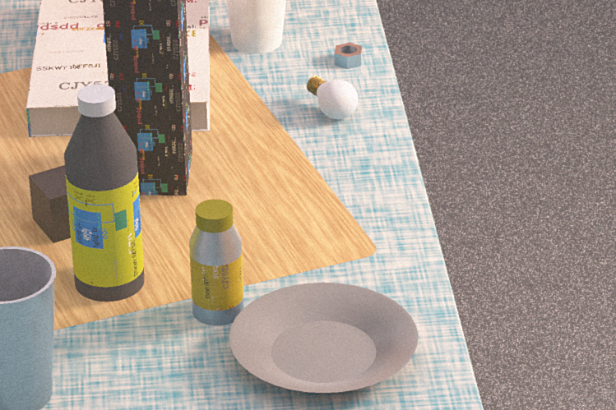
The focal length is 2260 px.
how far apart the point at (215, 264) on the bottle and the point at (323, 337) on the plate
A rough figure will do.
0.1 m
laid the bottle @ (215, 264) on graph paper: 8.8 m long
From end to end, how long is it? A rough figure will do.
It looks closer to 0.1 m, so I'd double-check that 8.8 m.
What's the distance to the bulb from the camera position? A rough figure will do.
2.1 m
